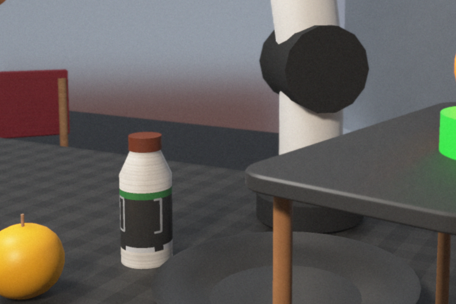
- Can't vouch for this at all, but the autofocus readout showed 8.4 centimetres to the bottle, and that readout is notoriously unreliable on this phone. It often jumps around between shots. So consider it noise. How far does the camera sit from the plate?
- About 59 centimetres.
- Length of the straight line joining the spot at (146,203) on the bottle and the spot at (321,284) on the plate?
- About 17.1 centimetres.
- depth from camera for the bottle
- About 62.3 centimetres.
